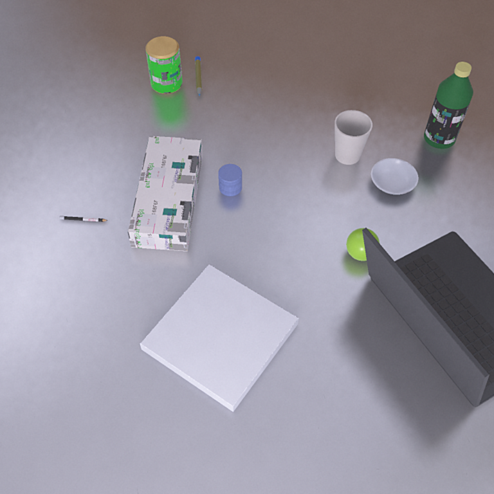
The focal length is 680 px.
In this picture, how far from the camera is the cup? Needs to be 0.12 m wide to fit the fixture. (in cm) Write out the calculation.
Physical span ≈ 6.6 cm
Edge pixels: (335, 137), (368, 137)
Span in the image = 368 − 335 = 33 px
Distance = focal length × physical span ÷ span in the image = 680 × 6.6 ÷ 33 = 136.0 cm
